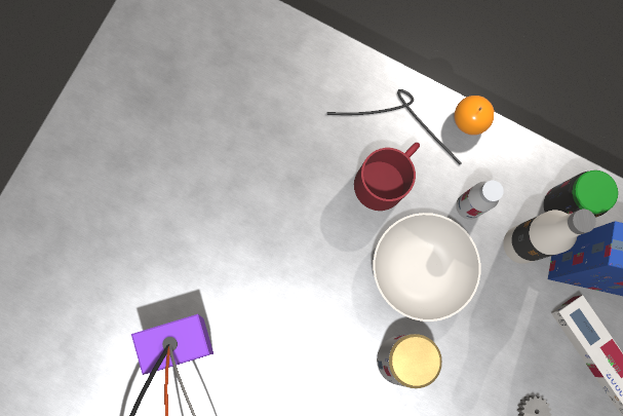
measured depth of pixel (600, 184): 45.2 inches
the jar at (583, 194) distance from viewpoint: 45 inches
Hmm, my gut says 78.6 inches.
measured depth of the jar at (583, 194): 45 inches
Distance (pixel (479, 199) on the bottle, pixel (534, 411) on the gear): 12.8 inches
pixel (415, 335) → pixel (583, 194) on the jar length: 12.3 inches
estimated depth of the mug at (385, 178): 49.1 inches
